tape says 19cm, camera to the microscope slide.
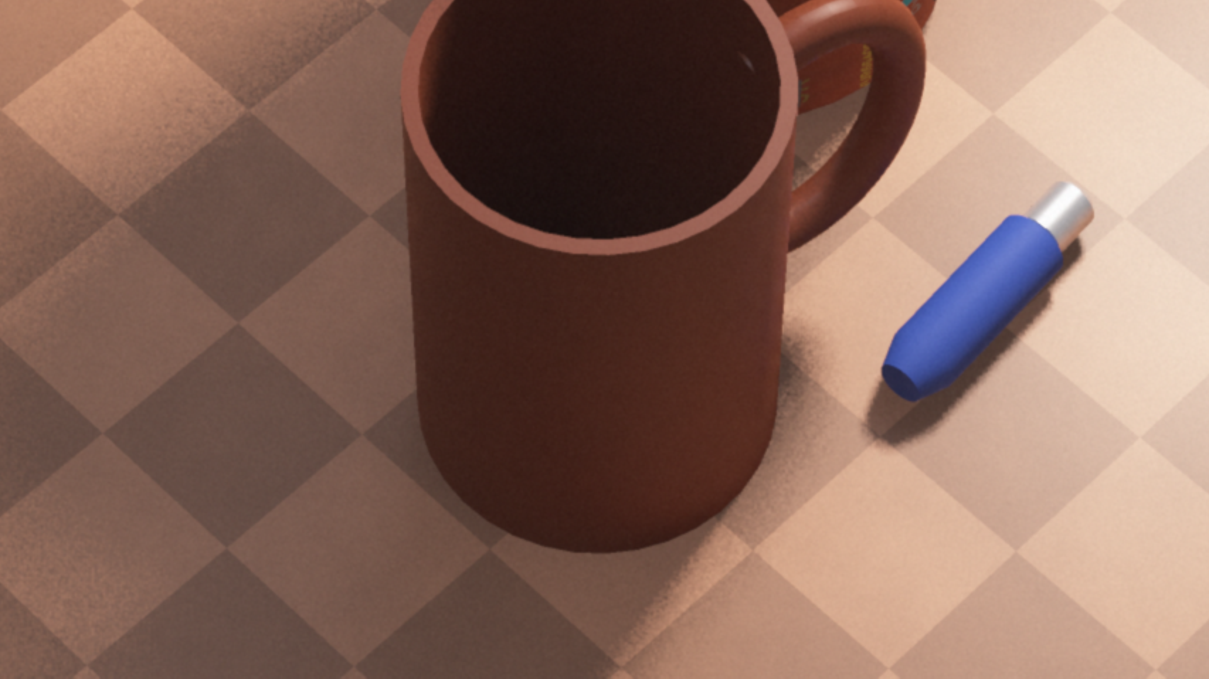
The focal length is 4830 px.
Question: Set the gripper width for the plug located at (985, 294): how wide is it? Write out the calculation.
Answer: Distance from the camera ≈ 91.8 cm
Endpoints: (961, 265), (1015, 315)
Size in pixels = √((1015 − 961)² + (315 − 265)²) = 74 px
Actual size = distance from the camera × size in pixels / focal length = 91.8 × 74 / 4830 = 1.4 cm
